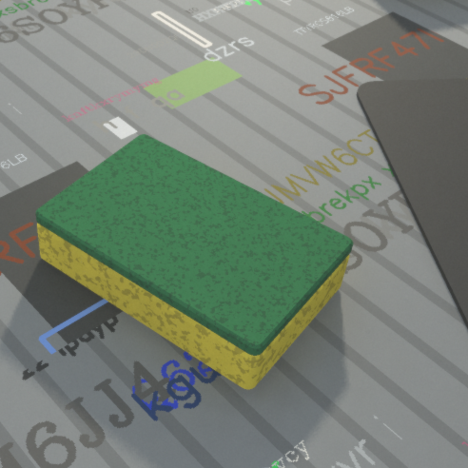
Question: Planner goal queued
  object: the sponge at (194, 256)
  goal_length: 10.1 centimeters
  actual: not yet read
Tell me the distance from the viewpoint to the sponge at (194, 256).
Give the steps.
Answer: True size ≈ 11.3 cm
Endpoints: (83, 176), (310, 322)
Size in the image = √((310 − 83)² + (322 − 176)²) = 270 px
Focal length ≈ 770 px
Distance from the camera = focal length × true size / size in the image = 770 × 11.3 / 270 = 32.2 cm
